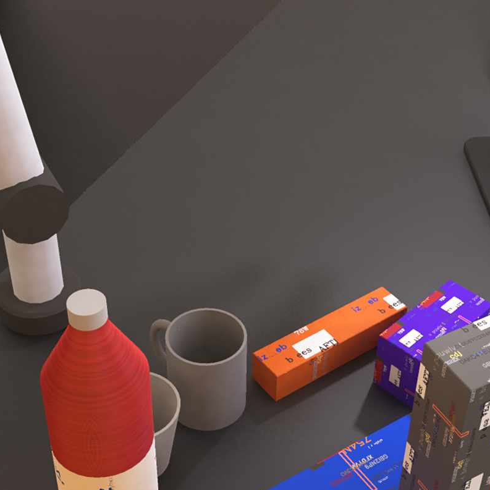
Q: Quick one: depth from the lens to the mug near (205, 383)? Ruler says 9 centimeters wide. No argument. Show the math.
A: Physical span = 9.0 cm (from the question)
Edges: (168, 380), (246, 357)
Apparent span = sqrt((246 - 168)**2 + (380 - 357)**2) = 81 px
Focal length ~ 1010 px
Distance from the camera = focal length * physical span / apparent span = 1010 * 9.0 / 81 = 112.2 cm
